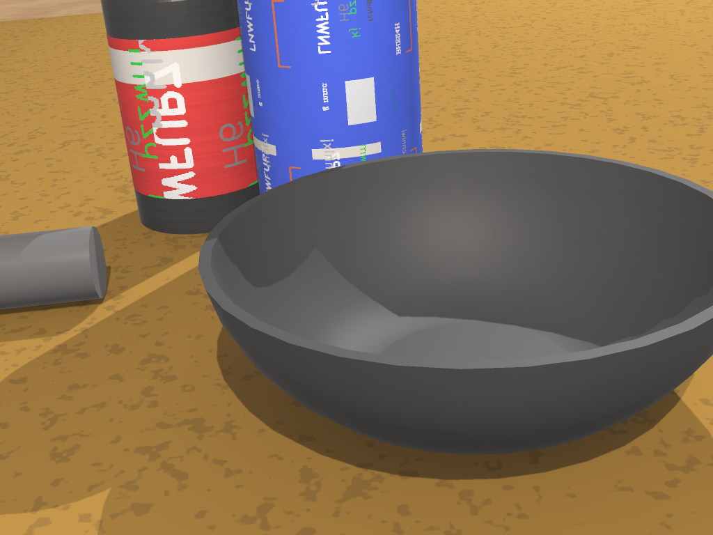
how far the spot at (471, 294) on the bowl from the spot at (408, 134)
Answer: 7.1 cm
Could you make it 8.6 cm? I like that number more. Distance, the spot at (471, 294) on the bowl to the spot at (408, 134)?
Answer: 7.1 cm
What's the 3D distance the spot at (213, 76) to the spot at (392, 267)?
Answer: 11.2 cm
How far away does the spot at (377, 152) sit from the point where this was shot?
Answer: 31.4 cm
